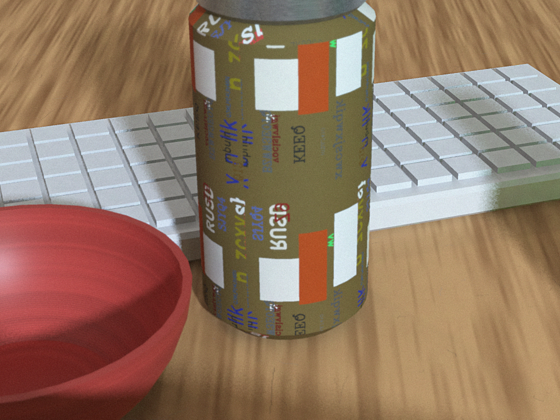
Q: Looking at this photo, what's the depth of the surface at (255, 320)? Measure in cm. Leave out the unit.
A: 38.3
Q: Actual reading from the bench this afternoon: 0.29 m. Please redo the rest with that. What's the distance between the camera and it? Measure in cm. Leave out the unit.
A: 29
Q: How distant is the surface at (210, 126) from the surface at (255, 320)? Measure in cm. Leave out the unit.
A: 5.5
